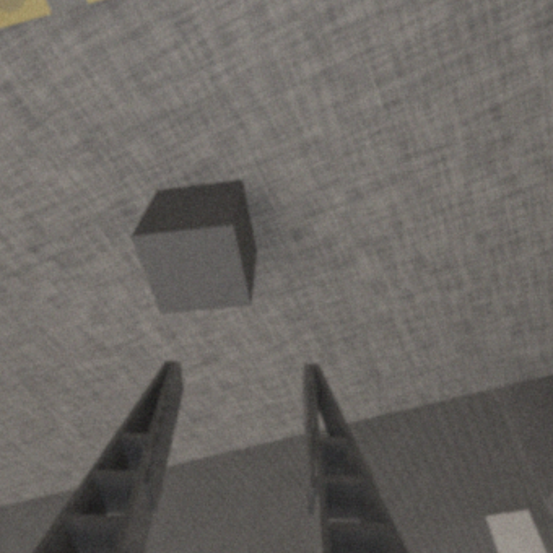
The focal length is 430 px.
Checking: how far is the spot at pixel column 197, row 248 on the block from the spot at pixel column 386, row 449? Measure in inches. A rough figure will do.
Roughly 65in

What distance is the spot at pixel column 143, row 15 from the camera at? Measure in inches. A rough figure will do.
Roughly 6in

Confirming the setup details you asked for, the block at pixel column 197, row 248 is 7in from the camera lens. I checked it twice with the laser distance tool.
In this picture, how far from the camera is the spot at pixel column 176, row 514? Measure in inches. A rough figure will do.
Roughly 81in

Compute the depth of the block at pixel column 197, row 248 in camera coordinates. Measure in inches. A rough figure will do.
7in

